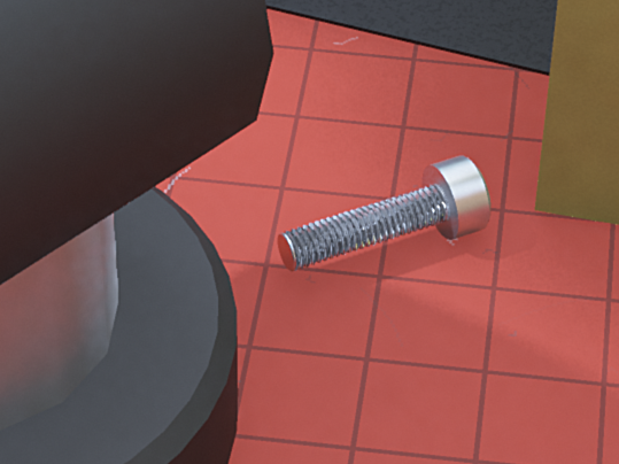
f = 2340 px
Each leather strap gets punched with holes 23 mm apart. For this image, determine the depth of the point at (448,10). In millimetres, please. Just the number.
634

